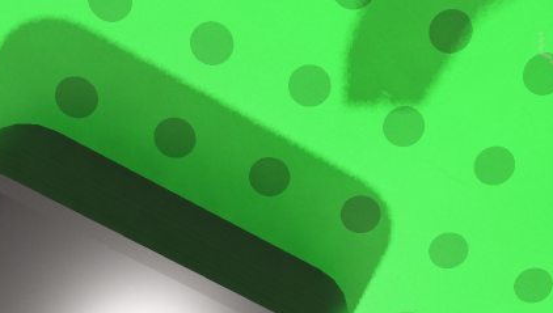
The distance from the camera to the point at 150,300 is 16.1 cm.
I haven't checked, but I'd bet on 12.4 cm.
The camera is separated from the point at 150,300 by 16.1 cm.
